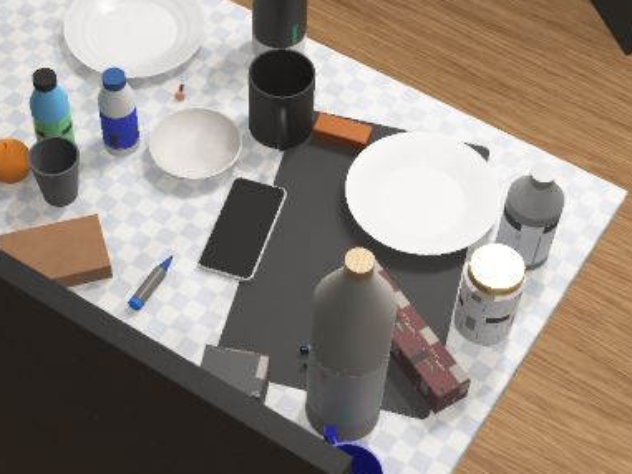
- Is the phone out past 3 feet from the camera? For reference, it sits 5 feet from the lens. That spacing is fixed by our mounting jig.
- Yep.
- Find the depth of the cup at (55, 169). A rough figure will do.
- Approximately 5 feet.
